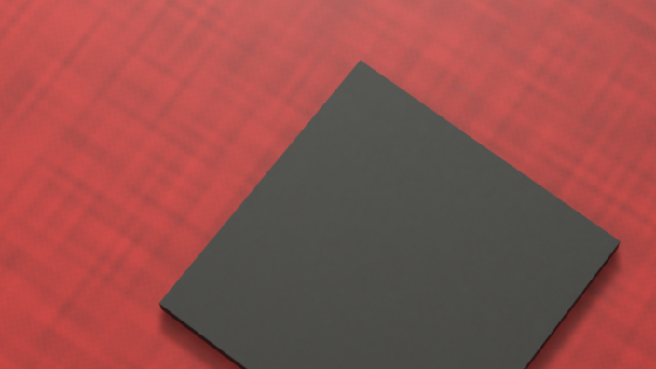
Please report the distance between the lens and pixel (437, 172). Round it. That's 37 centimetres.
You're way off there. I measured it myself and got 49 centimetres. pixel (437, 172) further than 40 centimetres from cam Yes
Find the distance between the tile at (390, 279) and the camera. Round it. The depth is 48 centimetres.
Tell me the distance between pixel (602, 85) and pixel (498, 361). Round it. It comes to 7 centimetres.
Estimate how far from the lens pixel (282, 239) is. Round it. Depth: 49 centimetres.
